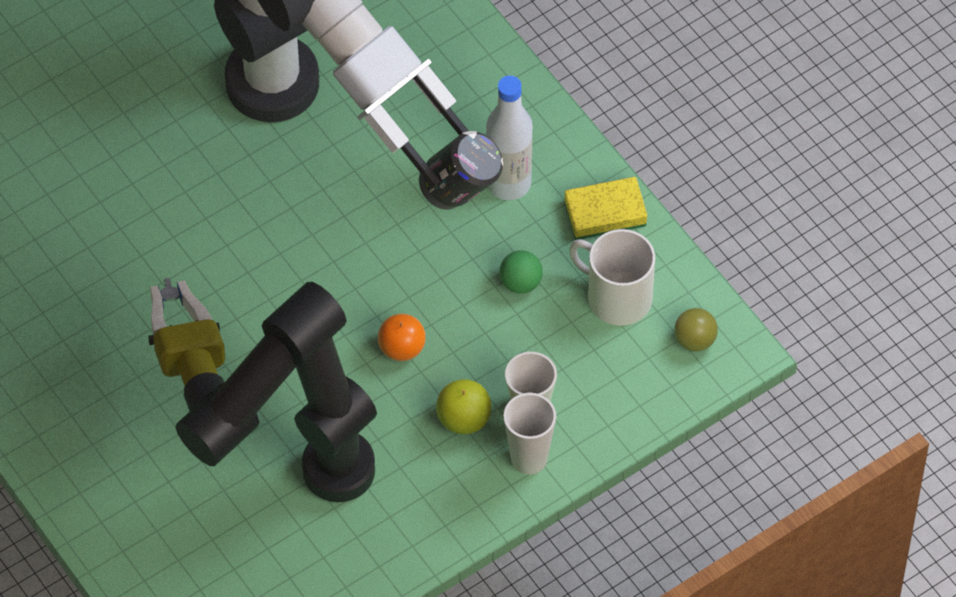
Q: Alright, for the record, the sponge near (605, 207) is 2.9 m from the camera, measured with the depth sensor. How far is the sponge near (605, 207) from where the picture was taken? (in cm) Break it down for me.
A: Distance from the camera = 290.0 cm (from the question)
Answer: 290.0 cm
